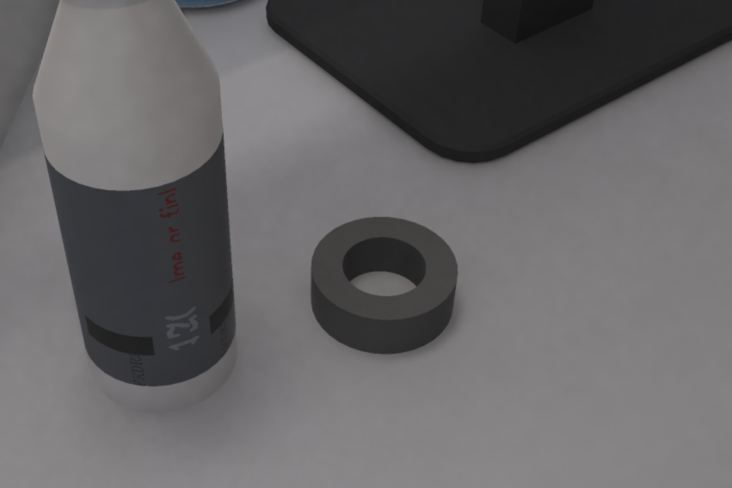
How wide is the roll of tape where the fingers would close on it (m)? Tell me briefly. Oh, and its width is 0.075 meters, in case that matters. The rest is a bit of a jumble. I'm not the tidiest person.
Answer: The stated value is 0.075 meters.
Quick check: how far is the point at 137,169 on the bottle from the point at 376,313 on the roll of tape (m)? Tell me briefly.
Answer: It comes to 0.172 meters.
